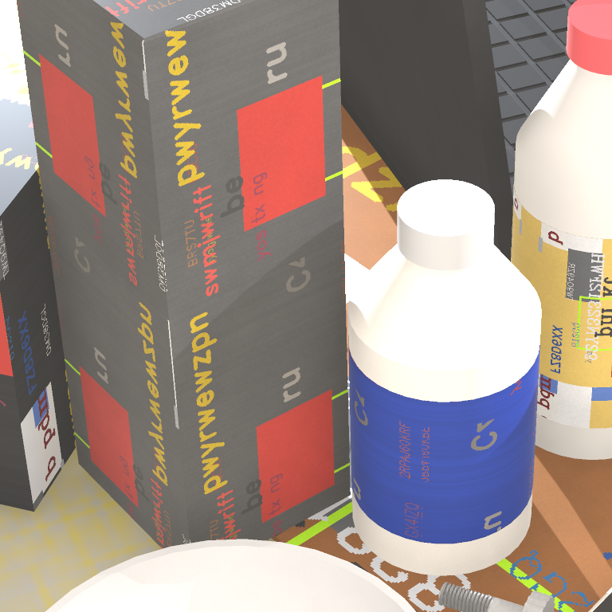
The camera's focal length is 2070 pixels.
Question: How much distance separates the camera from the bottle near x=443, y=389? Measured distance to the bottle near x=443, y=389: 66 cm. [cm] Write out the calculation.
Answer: Distance = 66.0 cm (from the question)
No estimate is needed, so the answer is 66.0 cm.
